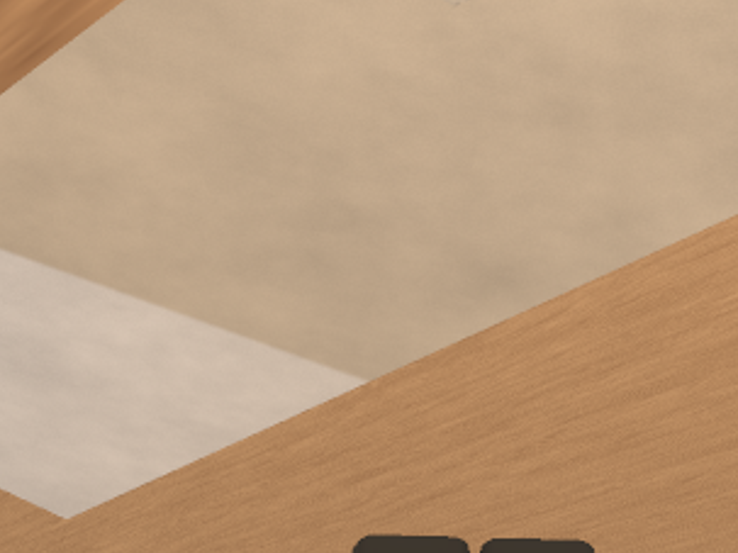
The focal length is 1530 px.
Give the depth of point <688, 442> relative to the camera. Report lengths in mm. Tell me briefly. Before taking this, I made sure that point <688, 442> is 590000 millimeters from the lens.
It looks closer to 2505 millimeters, so I'd double-check that 590000 millimeters.
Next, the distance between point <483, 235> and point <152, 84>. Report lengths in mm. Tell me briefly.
Close to 118 millimeters.
